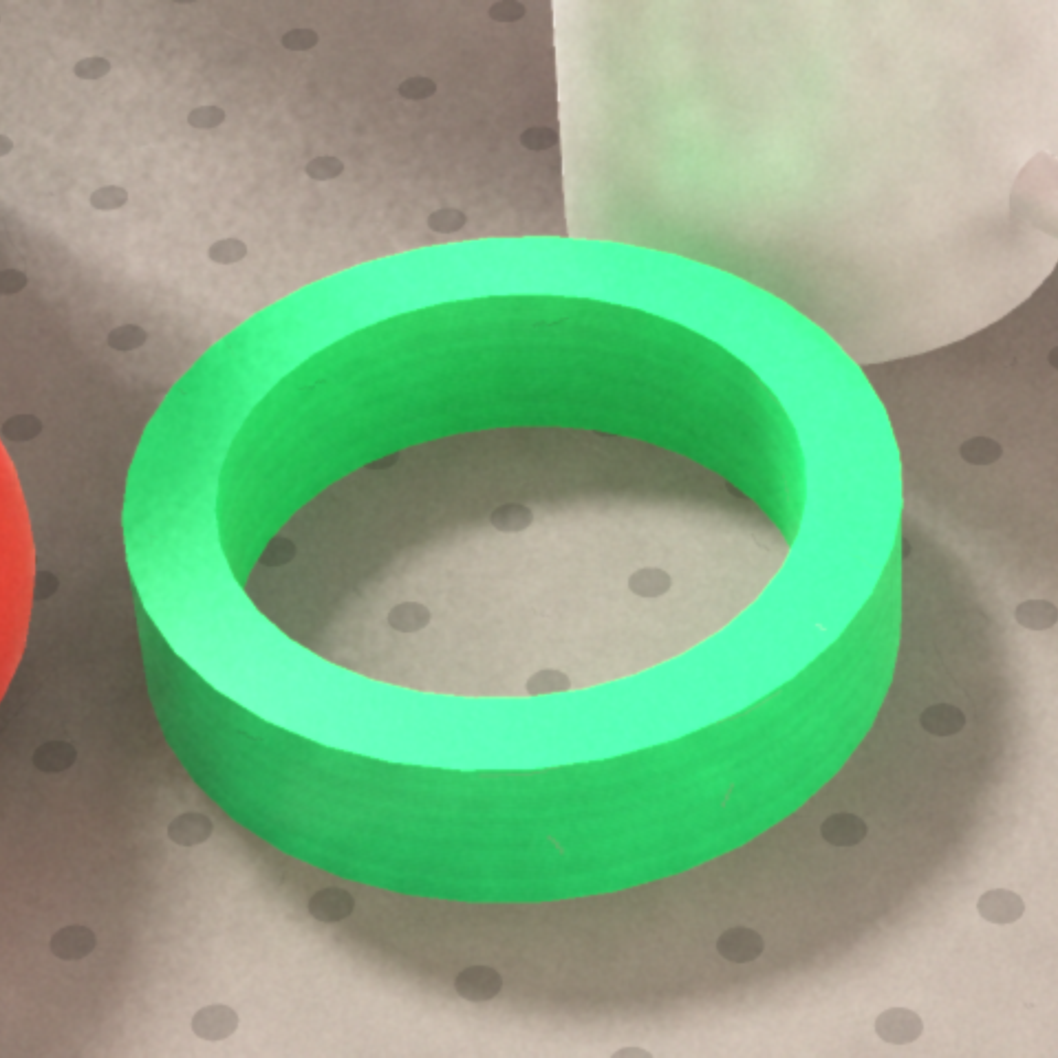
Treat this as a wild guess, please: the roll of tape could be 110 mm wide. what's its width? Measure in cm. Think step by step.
Depth ≈ 54.2 cm
Edges: (131, 584), (900, 555)
Span in the image = √((900 − 131)² + (584 − 555)²) = 770 px
Focal length ≈ 4310 px
True span = depth × span in the image ÷ focal length = 54.2 × 770 ÷ 4310 = 9.7 cm
